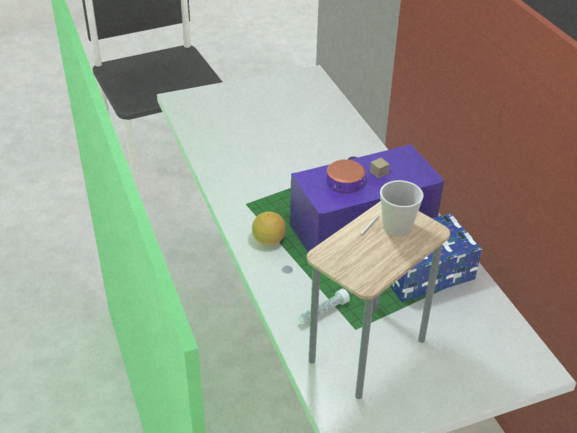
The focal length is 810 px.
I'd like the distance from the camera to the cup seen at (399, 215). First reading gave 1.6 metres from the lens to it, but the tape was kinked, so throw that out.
1.45 metres
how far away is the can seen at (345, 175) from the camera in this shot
1.8 metres
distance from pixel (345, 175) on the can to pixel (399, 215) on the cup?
0.37 metres
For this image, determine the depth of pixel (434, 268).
1.54 metres
